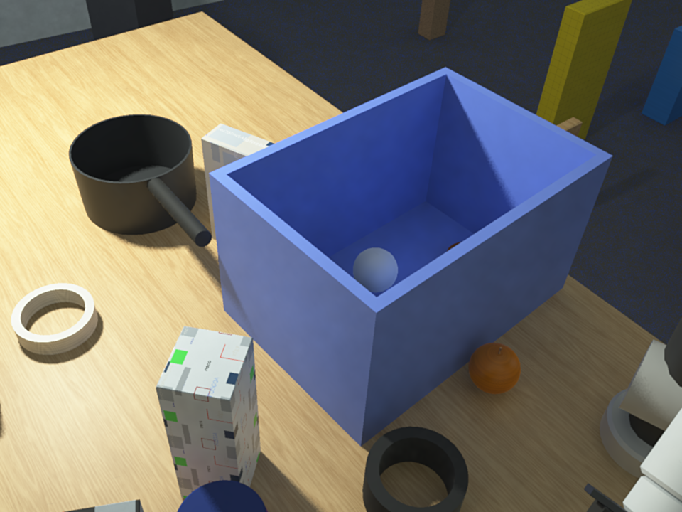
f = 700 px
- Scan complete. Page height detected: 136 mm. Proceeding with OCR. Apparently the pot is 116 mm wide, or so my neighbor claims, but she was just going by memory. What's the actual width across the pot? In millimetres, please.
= 160
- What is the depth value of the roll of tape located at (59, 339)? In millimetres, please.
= 825
